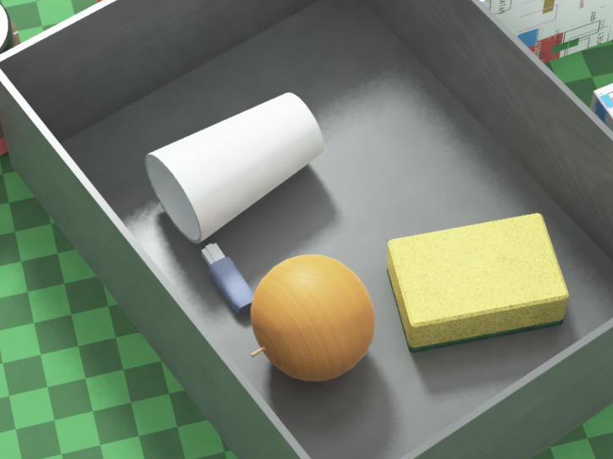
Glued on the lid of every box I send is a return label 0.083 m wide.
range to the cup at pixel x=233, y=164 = 1.3 m
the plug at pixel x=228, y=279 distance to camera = 1.3 m
